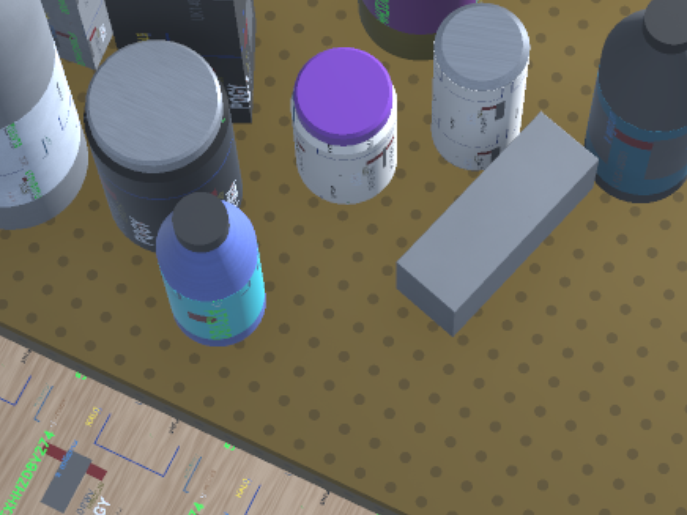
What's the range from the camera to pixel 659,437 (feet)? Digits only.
4.7
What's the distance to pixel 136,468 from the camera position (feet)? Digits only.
7.5
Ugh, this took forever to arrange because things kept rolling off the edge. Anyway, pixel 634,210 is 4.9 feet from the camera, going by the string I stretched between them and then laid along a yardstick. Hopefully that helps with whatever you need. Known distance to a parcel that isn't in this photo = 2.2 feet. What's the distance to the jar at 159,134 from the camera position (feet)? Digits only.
4.4
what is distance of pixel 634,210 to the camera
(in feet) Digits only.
4.9
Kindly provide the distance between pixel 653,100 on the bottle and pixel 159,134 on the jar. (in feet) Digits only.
0.9
